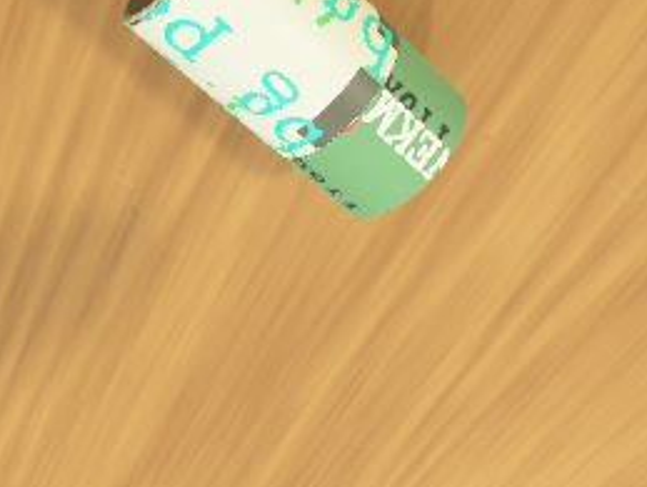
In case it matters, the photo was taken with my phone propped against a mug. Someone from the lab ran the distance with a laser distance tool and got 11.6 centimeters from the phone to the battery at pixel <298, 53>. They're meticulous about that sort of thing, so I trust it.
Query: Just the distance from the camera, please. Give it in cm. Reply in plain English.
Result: The camera is separated from the battery at pixel <298, 53> by 11.6 centimeters.
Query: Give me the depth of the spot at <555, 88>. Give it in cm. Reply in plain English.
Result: The spot at <555, 88> sits 14.9 centimeters from the camera.
